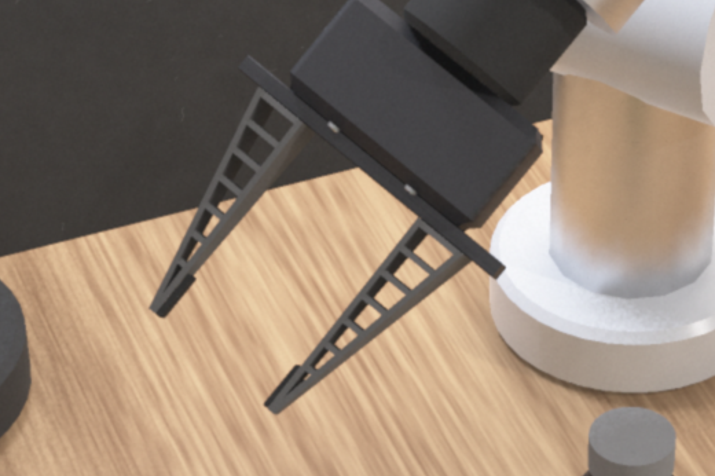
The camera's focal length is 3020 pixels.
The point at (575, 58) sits 1.229 m from the camera.
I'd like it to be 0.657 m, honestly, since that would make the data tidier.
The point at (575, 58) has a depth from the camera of 1.229 m.
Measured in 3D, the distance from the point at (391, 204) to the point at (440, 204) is 0.405 m.
